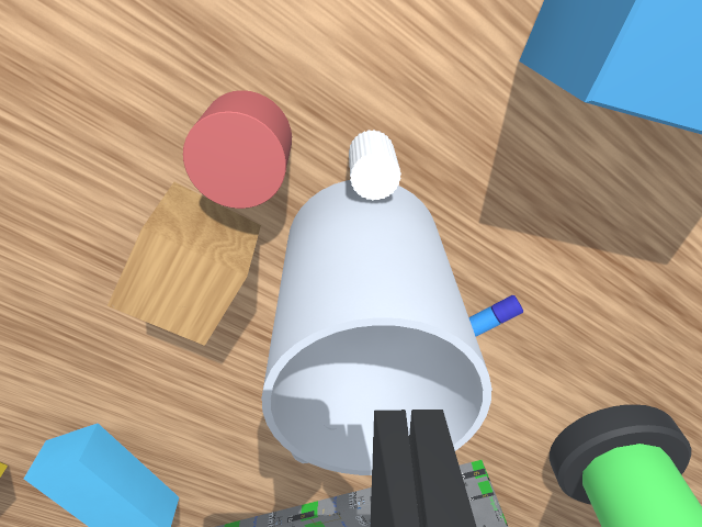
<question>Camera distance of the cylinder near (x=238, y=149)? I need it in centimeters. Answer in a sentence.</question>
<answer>The depth is 19.2 centimetres.</answer>
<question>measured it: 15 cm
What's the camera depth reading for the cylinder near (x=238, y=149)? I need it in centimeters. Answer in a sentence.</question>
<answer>No need to estimate: it's 15 centimetres.</answer>
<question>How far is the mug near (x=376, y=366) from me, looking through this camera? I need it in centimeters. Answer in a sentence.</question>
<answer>The camera is 18.4 centimetres from the mug near (x=376, y=366).</answer>
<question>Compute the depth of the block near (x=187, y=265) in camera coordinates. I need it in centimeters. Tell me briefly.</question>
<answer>Depth: 16 centimetres.</answer>
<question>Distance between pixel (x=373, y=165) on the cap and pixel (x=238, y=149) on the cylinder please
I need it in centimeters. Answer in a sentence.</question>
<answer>I get 4.3 centimetres.</answer>
